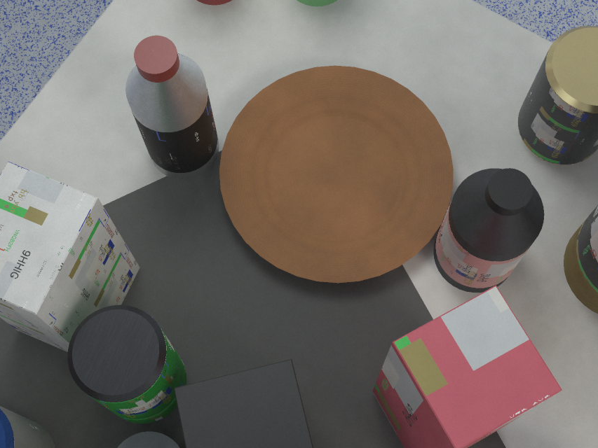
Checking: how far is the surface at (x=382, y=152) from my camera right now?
roughly 81.2 centimetres
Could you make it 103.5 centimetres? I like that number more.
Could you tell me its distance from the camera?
roughly 81.2 centimetres
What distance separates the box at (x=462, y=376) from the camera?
roughly 56.3 centimetres
